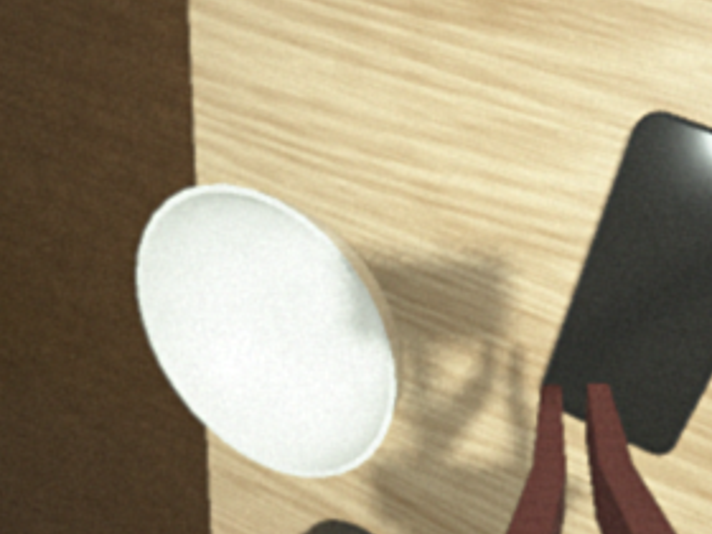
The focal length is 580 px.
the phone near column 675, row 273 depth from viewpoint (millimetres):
209
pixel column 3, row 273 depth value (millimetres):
2320
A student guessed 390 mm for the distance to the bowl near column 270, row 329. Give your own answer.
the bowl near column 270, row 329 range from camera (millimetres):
366
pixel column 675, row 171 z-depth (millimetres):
200
